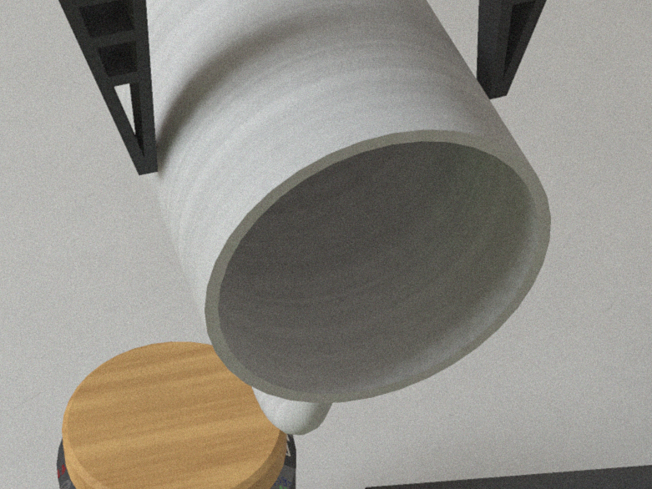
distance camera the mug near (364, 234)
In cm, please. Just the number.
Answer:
44.2
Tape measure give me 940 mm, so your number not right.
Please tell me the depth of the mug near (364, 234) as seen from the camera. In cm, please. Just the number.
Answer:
94
